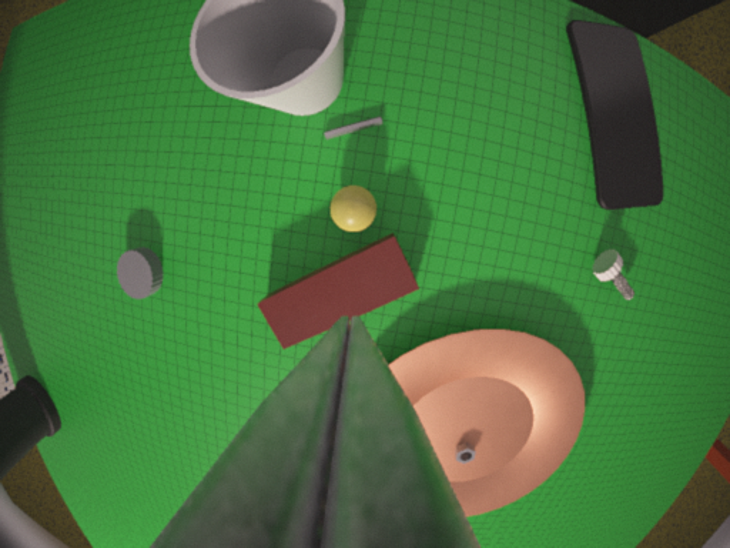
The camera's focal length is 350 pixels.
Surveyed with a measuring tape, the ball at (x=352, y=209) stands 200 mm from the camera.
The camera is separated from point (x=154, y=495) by 325 mm.
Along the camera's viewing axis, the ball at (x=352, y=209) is 200 mm out.
